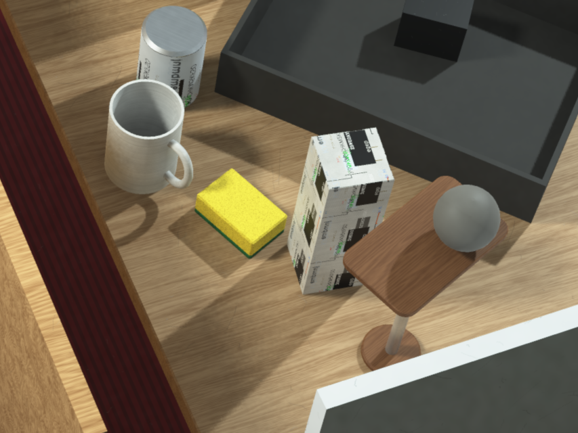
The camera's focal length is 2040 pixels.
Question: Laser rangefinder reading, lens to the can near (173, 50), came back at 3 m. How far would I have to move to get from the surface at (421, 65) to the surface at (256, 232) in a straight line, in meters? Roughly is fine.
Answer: Straight line: 0.5 m.

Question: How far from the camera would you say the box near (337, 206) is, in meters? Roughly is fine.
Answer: 2.8 m.

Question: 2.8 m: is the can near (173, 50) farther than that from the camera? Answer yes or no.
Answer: Yes.

